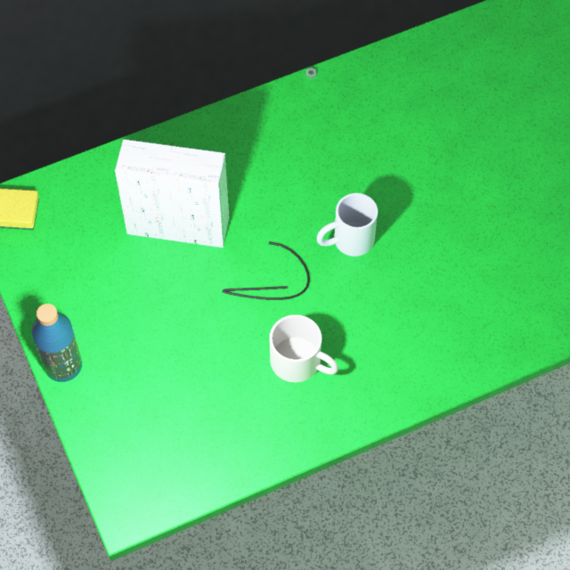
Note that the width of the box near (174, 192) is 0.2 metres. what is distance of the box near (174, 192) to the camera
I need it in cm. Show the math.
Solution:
Real size ≈ 20.0 cm (given)
Endpoints: (118, 186), (227, 200)
Size in pixels = √((227 - 118)² + (200 - 186)²) = 110 px
Focal length ≈ 1470 px
Distance from the camera = focal length · real size / size in pixels = 1470 · 20.0 / 110 = 267.3 cm
